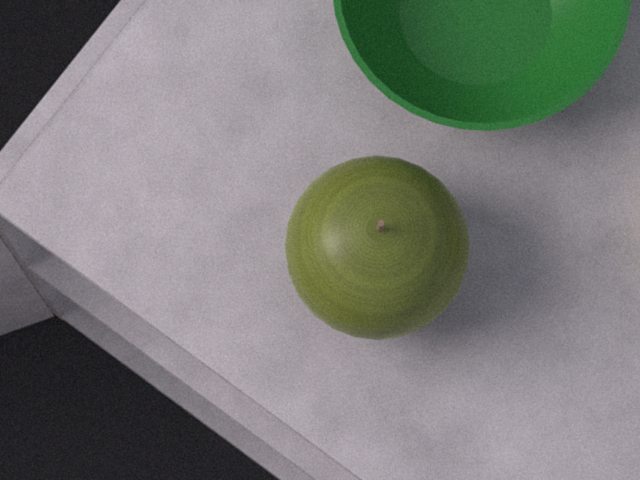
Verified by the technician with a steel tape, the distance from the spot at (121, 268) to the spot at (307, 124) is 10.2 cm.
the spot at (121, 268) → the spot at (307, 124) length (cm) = 10.2
